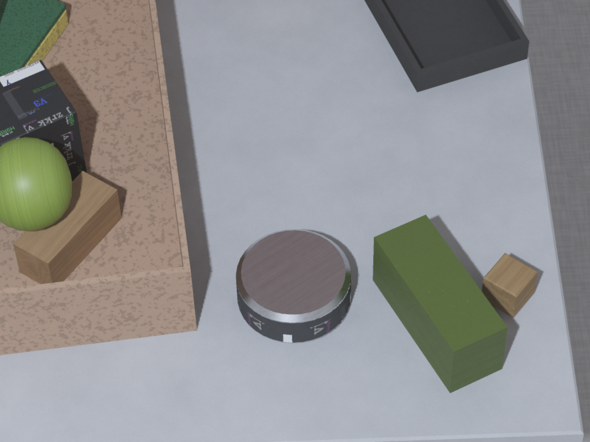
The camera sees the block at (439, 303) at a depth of 132 cm.
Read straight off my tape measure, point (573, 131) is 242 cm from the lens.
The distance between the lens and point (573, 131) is 242 cm.
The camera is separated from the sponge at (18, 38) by 153 cm.
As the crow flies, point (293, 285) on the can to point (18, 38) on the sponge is 34 cm.
